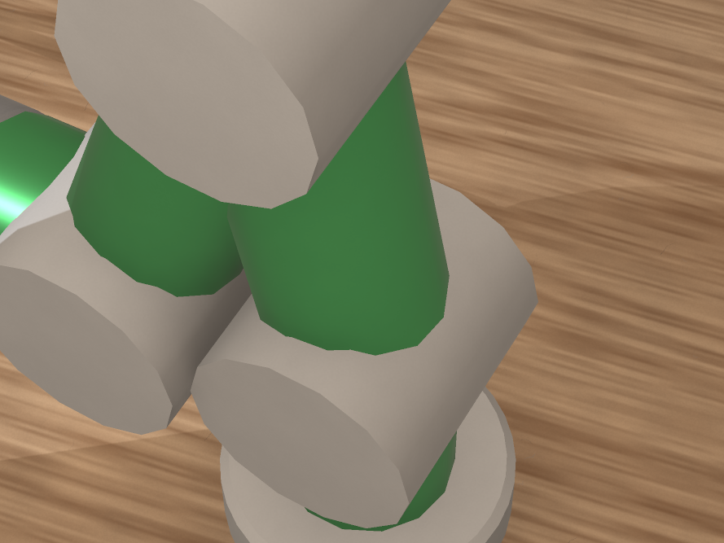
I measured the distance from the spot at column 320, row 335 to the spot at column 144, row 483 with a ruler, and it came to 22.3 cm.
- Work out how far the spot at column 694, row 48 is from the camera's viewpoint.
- 116.2 cm
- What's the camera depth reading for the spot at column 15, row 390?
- 103.1 cm
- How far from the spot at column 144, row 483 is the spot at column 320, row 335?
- 22.3 cm
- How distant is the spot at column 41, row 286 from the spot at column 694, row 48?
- 48.1 cm
